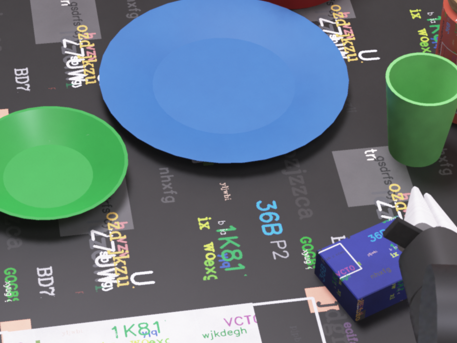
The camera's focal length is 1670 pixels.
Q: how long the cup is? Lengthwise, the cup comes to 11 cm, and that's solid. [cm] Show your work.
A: Real size = 11.0 cm, as given
There's nothing to calculate: the length is 11.0 cm.
